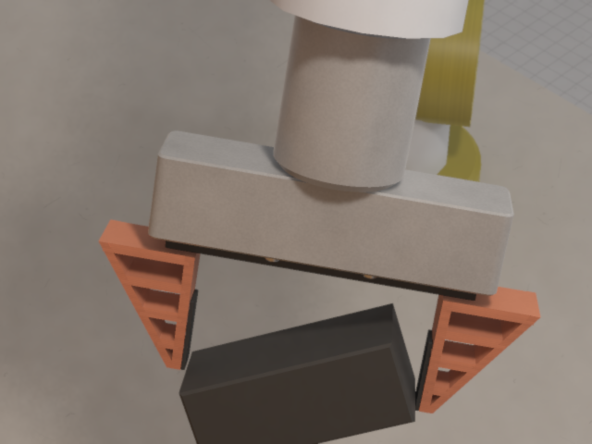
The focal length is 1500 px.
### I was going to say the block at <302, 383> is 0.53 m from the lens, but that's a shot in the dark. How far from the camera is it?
0.522 m

